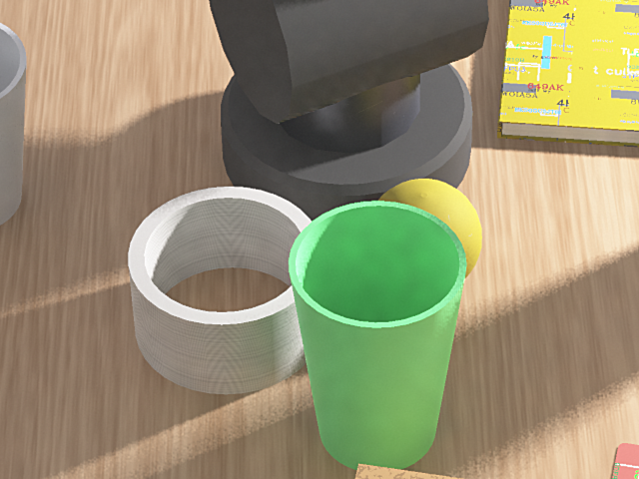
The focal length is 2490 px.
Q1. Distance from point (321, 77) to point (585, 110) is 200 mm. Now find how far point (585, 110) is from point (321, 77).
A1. 200 mm.

